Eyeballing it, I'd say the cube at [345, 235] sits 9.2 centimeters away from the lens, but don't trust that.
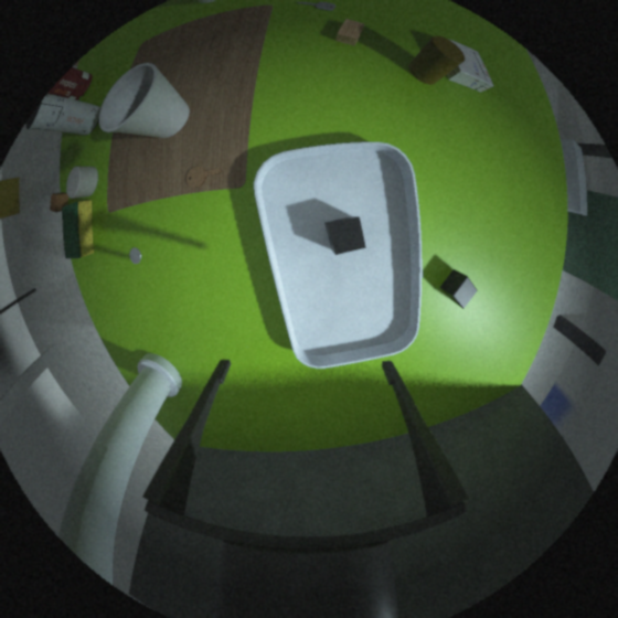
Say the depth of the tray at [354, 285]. About 24.2 centimeters.
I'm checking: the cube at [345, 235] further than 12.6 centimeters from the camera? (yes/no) Yes.
